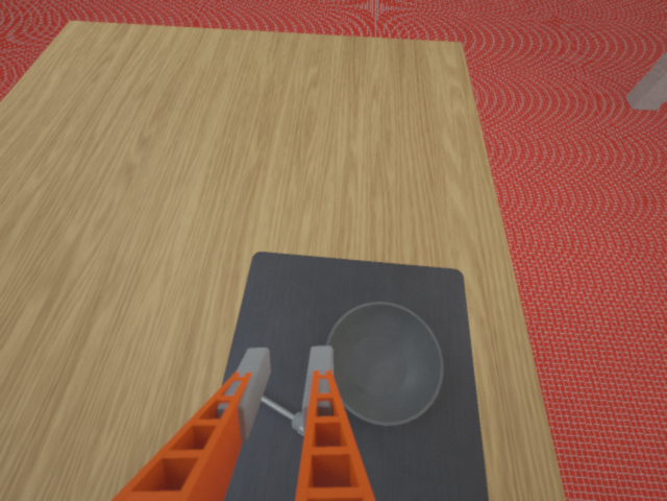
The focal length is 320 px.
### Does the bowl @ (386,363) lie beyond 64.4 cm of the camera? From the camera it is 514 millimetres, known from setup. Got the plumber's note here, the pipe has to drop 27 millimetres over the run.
Nope.

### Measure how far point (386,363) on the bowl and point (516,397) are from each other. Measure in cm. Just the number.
20.4

